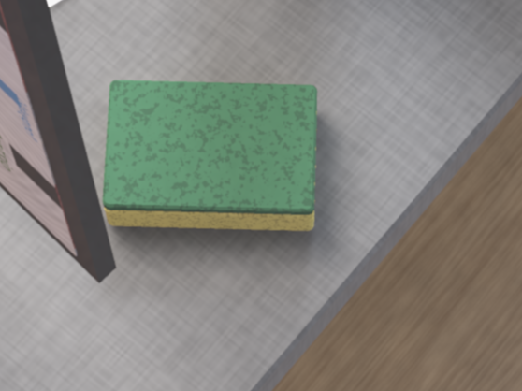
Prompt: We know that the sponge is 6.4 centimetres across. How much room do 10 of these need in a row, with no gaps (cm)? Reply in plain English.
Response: That comes to 64 centimetres.

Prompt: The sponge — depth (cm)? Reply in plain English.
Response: 93.6 centimetres.

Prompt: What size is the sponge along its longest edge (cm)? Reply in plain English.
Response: It's 9.1 centimetres long.

